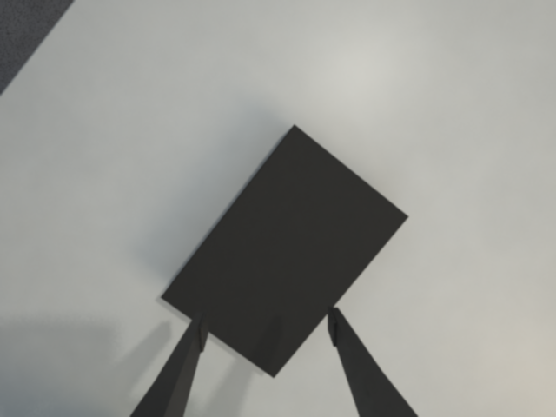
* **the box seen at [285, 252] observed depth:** 24.2 centimeters.
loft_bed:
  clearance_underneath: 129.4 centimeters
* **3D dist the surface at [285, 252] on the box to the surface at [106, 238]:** 12.5 centimeters.
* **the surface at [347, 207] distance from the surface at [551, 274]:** 16.4 centimeters.
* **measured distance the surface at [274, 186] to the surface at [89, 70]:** 14.2 centimeters.
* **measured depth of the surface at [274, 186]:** 23.6 centimeters.
